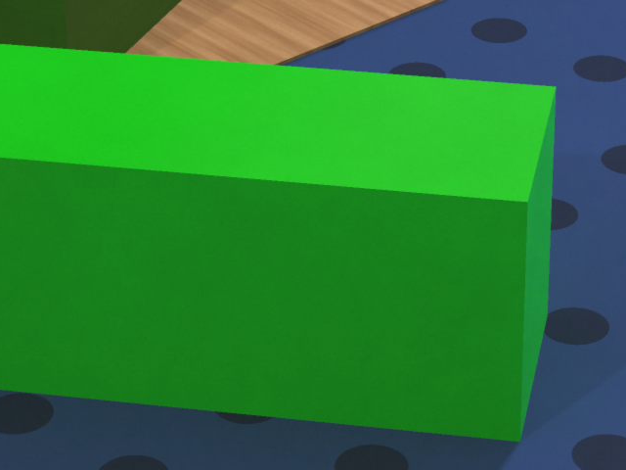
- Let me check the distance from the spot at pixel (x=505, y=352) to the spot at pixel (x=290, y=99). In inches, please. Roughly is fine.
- About 3 inches apart.
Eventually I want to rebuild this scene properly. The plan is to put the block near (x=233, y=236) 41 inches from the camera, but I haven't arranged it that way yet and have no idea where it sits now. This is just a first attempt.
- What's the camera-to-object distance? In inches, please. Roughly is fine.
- I'd estimate 21 inches.
